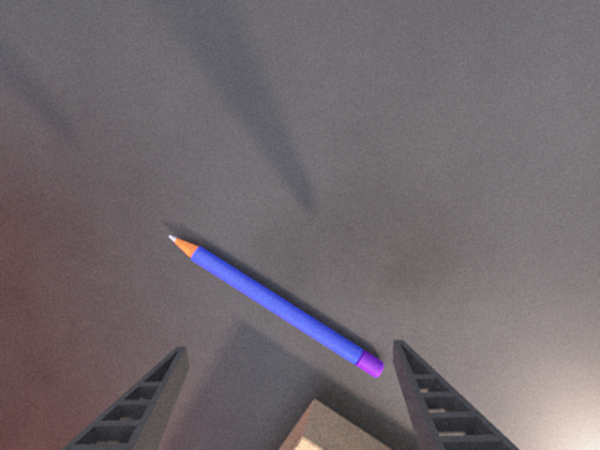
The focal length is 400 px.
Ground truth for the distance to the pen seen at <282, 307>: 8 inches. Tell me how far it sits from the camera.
8 inches
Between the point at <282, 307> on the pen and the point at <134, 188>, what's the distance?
about 4 inches
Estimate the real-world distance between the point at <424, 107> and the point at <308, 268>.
about 4 inches
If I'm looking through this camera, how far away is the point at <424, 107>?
about 7 inches
